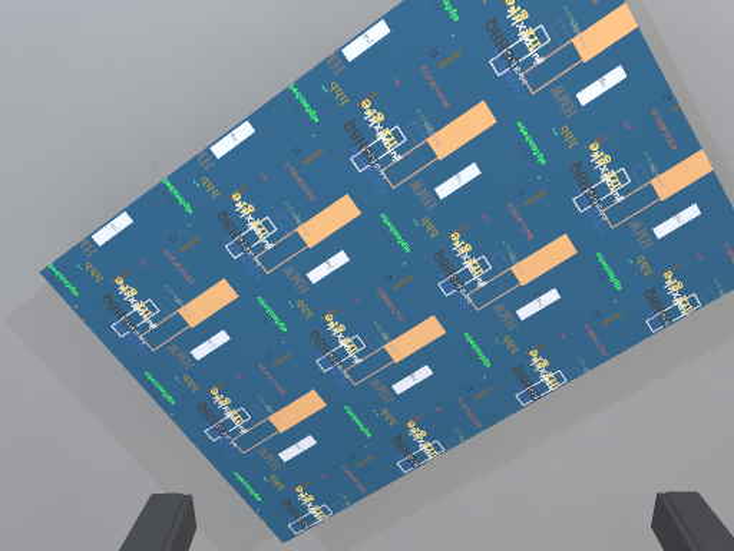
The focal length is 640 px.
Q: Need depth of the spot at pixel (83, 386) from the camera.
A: Approx. 0.269 meters
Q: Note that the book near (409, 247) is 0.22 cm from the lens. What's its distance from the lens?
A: Roughly 0.221 meters. The 0.22 cm figure must have the wrong number or unit.
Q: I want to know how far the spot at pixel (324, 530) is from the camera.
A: Approx. 0.291 meters
